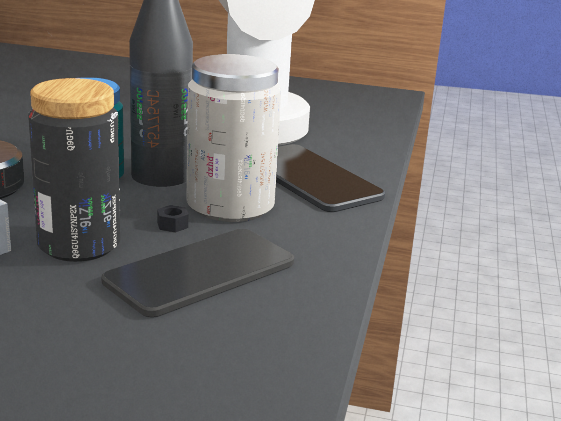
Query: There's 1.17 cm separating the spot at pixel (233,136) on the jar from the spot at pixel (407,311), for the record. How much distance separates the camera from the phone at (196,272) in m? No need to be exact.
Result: 0.67m
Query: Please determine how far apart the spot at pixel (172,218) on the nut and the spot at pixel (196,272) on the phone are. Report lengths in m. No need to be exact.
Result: 0.09m
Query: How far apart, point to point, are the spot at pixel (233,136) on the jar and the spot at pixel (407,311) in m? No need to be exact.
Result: I think there's been a mix-up: it looks like 1.17m, not 1.17 cm.
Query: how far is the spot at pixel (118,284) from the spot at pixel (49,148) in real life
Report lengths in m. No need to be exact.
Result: 0.12m
